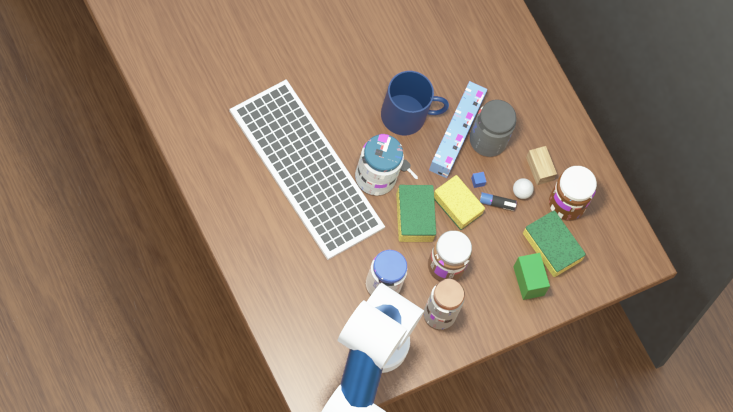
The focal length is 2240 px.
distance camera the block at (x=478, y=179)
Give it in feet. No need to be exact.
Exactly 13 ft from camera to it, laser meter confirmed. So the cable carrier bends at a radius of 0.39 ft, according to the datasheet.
13 ft.
